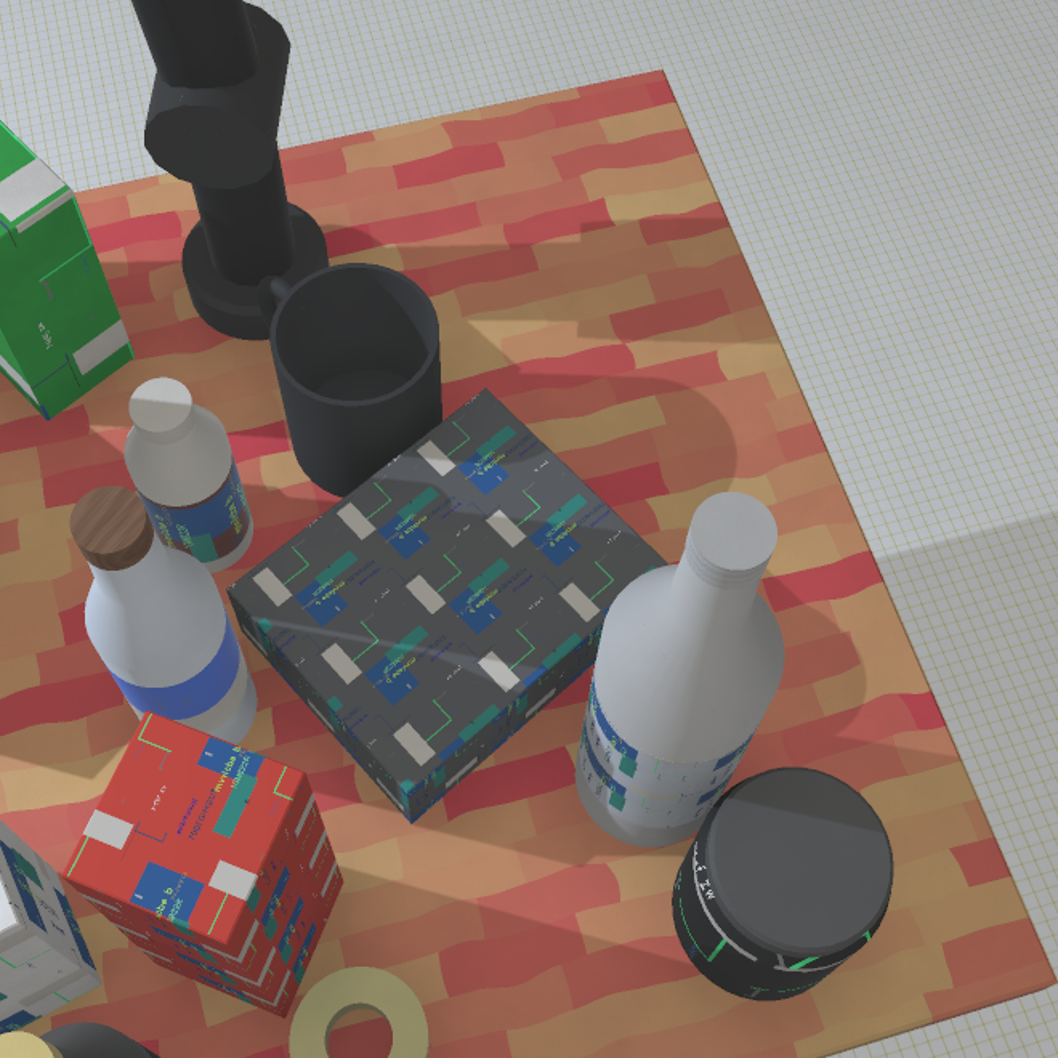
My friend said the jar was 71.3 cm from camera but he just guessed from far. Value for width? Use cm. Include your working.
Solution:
Depth: about 65.4 cm
Edges: (708, 811), (851, 954)
Size in pixels = sqrt((851 - 708)^2 + (954 - 811)^2) = 202 px
Focal length: about 1520 px
Real size = depth * size in pixels / focal length = 65.4 * 202 / 1520 = 8.7 cm
